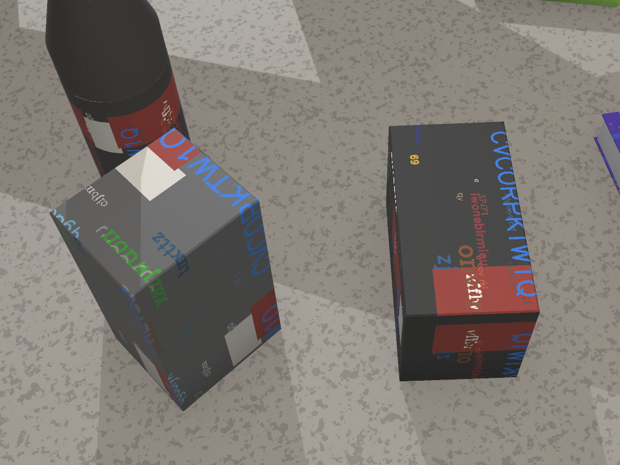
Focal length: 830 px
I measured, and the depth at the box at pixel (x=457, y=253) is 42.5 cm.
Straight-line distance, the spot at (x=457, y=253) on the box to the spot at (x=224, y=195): 12.4 cm.
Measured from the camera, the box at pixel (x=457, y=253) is 42.5 cm away.
